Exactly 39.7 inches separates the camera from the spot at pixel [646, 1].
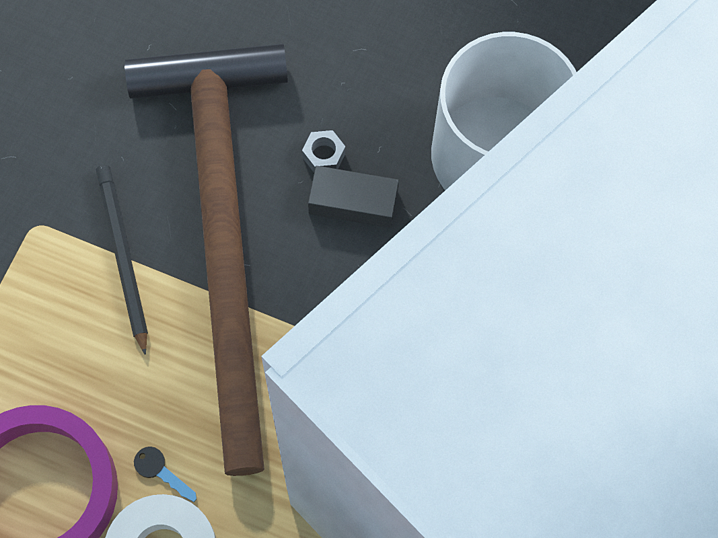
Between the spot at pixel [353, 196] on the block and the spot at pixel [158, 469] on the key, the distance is 8.7 inches.
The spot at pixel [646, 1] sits 39.7 inches from the camera.
